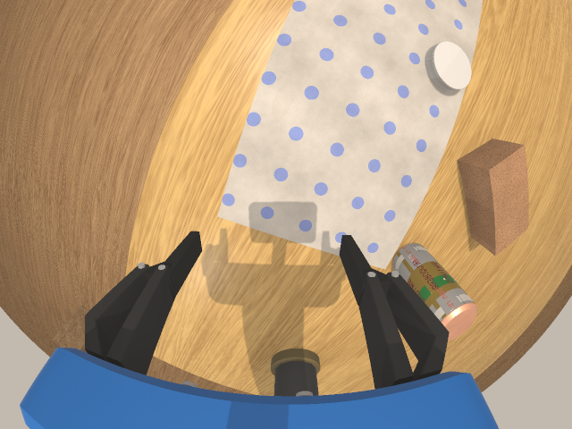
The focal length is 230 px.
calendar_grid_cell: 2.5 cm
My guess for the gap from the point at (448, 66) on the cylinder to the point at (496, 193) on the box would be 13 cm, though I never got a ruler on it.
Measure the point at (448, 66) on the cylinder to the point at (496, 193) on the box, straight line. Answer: ~15.4 cm
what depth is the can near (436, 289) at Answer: ~19.8 cm
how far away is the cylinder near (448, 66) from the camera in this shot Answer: ~18.2 cm
